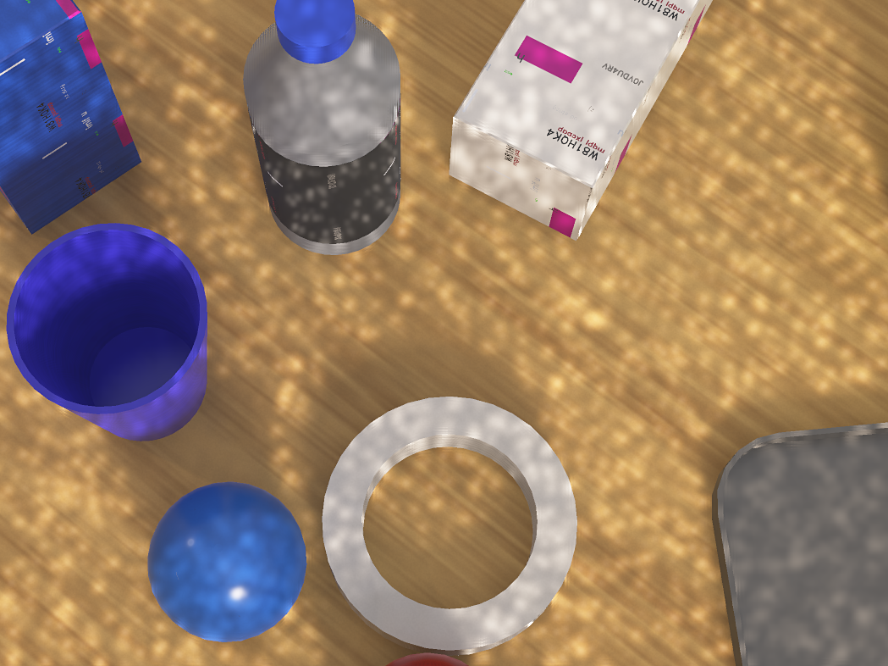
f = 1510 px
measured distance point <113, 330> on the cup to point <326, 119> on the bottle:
168 millimeters.
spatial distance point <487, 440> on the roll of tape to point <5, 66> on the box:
257 millimeters.
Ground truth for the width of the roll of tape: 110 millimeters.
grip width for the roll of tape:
110 millimeters.
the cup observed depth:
694 millimeters.
